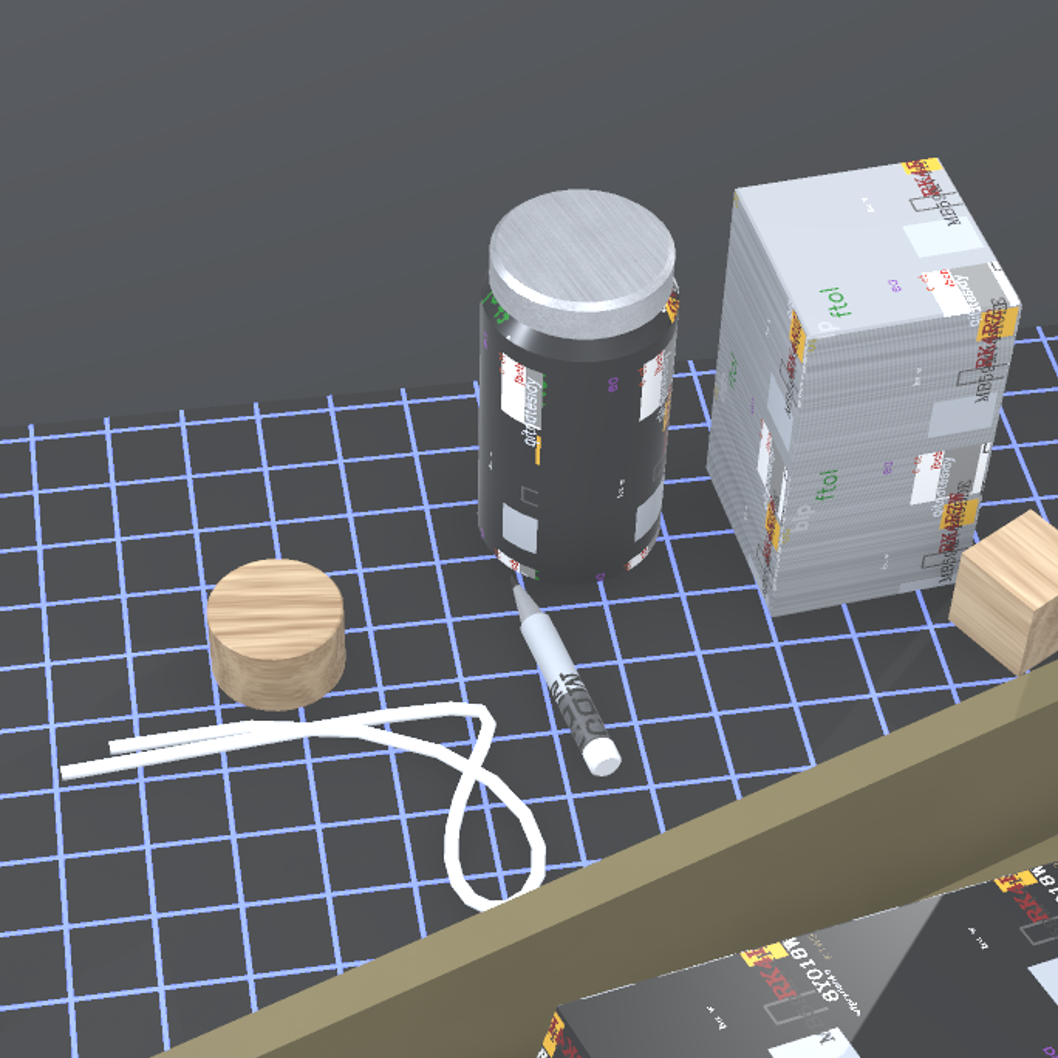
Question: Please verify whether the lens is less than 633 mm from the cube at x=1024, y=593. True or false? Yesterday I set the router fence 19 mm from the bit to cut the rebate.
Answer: False.

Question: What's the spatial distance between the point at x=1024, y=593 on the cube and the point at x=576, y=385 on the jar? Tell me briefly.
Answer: Close to 160 mm.

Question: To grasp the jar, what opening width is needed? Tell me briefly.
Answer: Probably around 59 mm.

